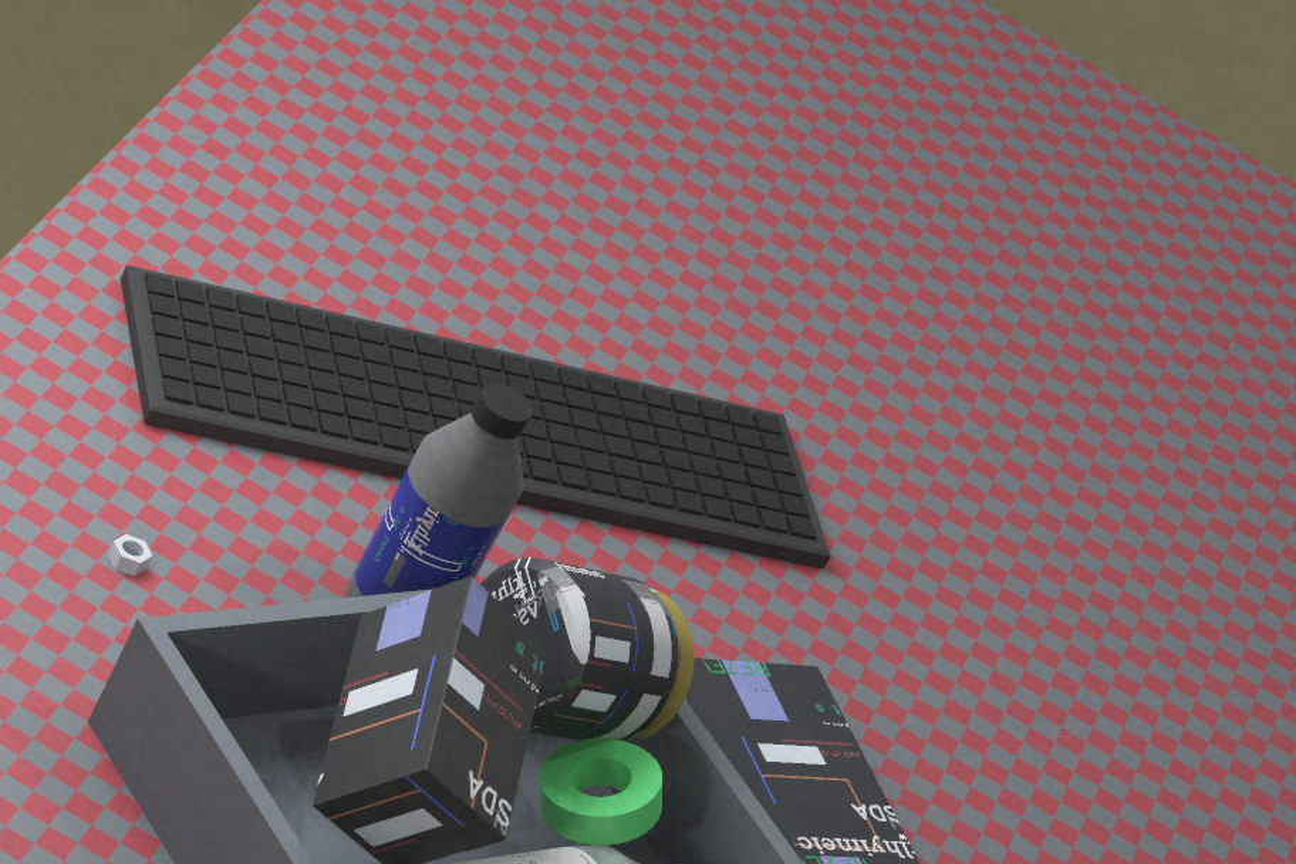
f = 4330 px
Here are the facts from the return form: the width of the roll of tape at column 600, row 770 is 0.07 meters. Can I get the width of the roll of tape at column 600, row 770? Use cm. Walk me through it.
Real span = 7.0 cm (your figure)
So the width is 7.0 cm.
